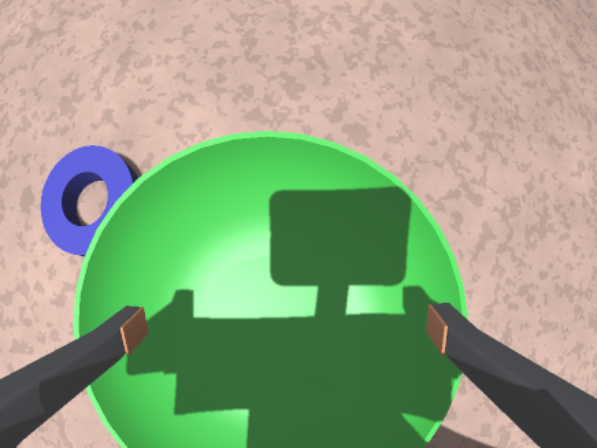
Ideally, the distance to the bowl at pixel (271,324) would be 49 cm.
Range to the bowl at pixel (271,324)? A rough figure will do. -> 20 cm.
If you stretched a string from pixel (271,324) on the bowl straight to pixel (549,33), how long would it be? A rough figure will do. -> 36 cm.
